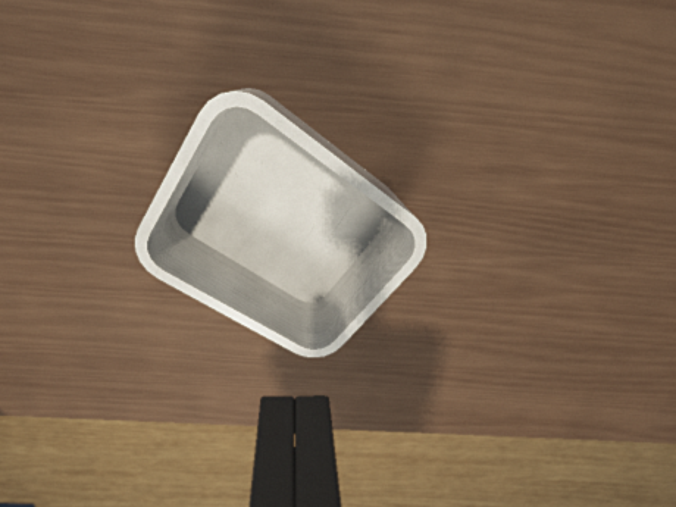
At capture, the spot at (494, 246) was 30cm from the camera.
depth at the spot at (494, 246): 30cm
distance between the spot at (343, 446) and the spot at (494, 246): 129cm
